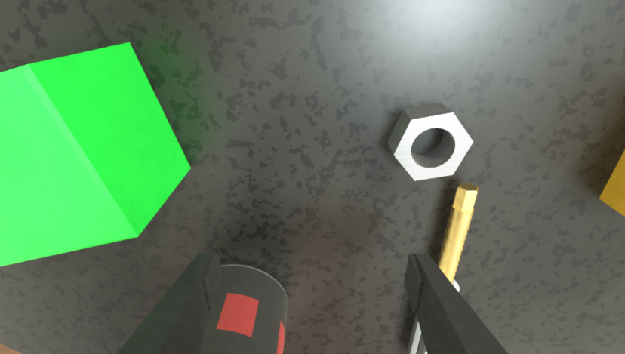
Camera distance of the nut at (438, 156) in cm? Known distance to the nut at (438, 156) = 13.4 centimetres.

13.4 centimetres

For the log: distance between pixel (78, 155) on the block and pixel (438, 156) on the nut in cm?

~12.3 centimetres

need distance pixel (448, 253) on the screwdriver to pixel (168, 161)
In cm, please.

~12.7 centimetres

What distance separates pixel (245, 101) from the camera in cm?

~13.2 centimetres

